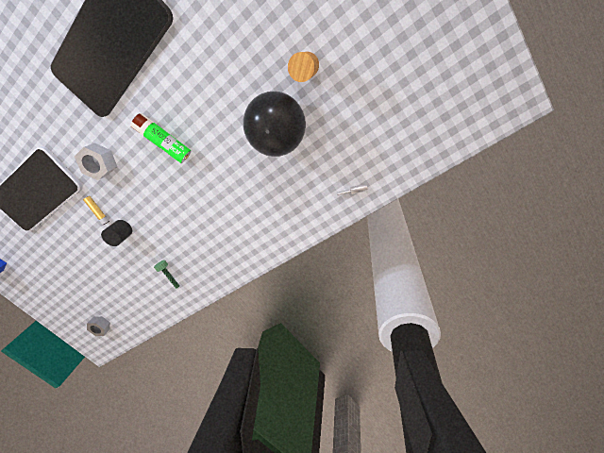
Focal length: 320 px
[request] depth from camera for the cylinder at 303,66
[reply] roughly 296 millimetres
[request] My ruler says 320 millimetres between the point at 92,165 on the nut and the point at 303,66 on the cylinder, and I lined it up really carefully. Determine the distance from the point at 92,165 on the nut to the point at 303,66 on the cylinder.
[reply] 320 millimetres
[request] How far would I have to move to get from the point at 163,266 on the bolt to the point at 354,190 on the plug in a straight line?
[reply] roughly 313 millimetres
